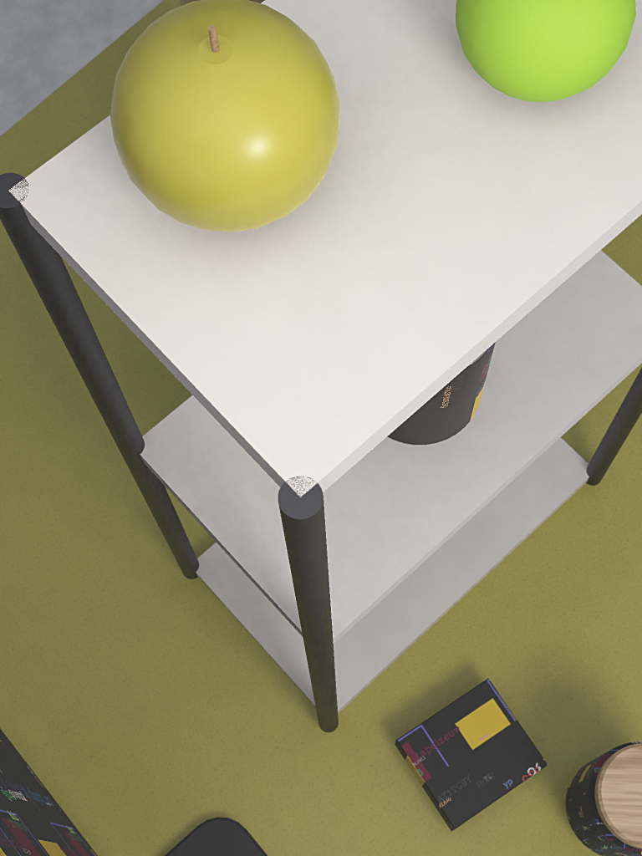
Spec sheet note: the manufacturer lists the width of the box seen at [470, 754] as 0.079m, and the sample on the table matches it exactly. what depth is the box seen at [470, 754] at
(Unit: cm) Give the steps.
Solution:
True size = 7.9 cm (your figure)
Edge pixels: (422, 786), (518, 722)
Apparent size = √((518 − 422)² + (786 − 722)²) = 115 px
Focal length ≈ 1230 px
Depth = focal length × true size / apparent size = 1230 × 7.9 / 115 = 84.5 cm
